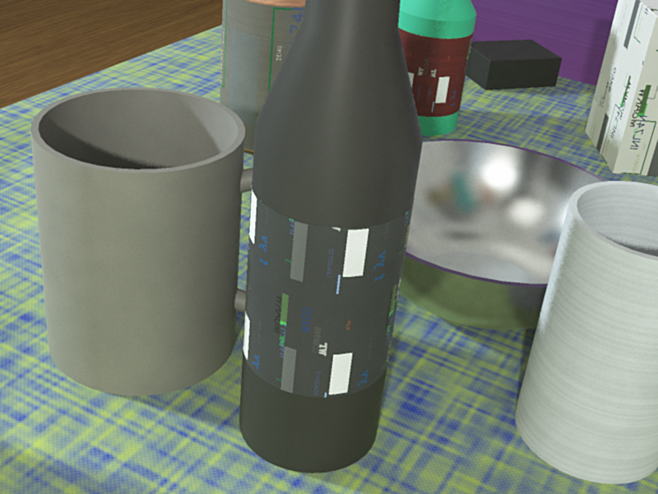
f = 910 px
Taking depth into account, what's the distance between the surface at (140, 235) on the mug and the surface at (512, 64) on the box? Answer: I'd say 49.2 cm.
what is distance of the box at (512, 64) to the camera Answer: Close to 76.5 cm.
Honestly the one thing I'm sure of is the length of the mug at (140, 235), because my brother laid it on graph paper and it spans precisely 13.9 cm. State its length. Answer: Using the given value, 13.9 cm.
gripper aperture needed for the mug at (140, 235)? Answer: 8.5 cm wide.
